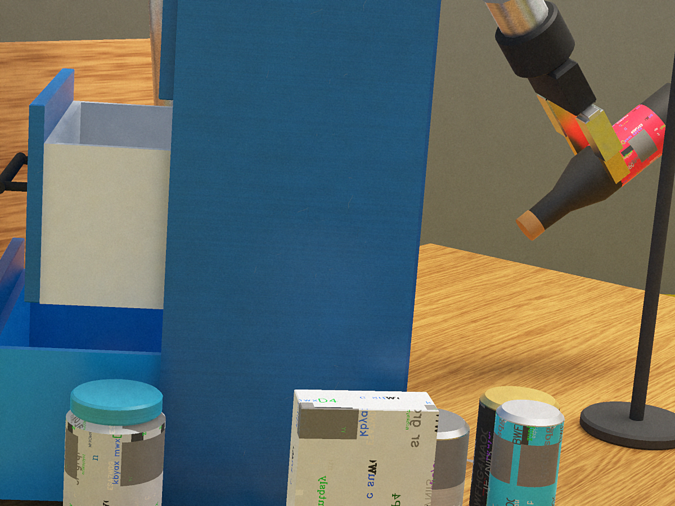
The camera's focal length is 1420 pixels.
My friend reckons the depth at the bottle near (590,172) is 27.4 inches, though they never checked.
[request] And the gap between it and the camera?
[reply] Roughly 61.8 inches
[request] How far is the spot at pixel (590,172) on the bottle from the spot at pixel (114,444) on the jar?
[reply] Roughly 27.8 inches
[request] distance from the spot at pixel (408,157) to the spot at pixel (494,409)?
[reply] Roughly 8.5 inches
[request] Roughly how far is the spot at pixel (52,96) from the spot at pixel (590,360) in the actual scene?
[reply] Roughly 32.2 inches
